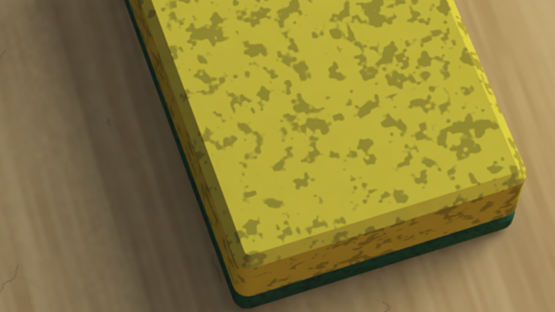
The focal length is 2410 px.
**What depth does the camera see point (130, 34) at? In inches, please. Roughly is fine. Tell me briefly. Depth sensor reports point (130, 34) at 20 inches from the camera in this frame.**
20 inches from the camera.

